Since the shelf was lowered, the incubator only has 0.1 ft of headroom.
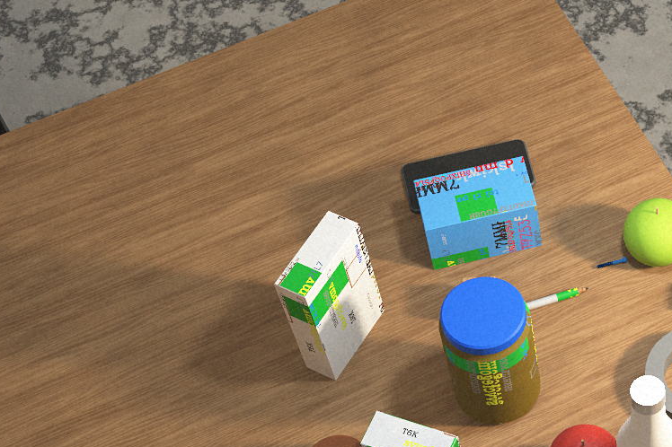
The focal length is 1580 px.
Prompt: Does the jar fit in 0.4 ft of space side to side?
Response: Yes.

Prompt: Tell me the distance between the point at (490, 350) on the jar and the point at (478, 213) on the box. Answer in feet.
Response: 0.7

